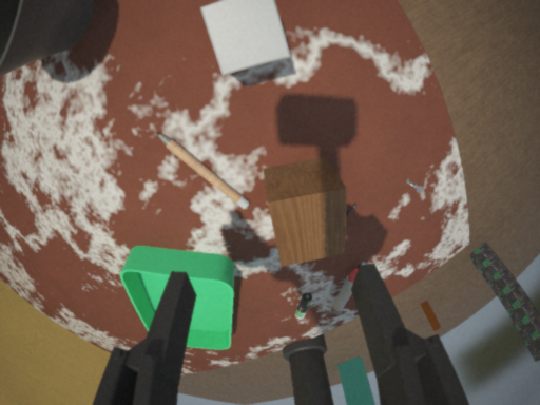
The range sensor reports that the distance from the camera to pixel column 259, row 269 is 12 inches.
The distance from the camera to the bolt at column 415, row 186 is 10 inches.
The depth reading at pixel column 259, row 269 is 12 inches.
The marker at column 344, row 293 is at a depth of 13 inches.
